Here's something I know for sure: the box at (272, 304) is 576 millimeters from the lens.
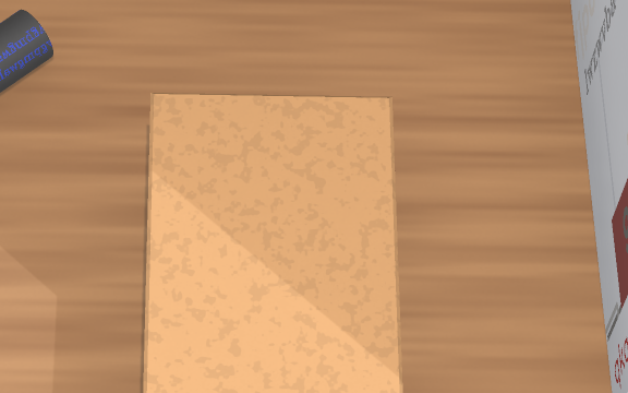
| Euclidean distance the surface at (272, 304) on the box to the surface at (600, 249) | 115 millimeters |
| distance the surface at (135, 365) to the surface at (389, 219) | 87 millimeters |
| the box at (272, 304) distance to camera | 576 millimeters |
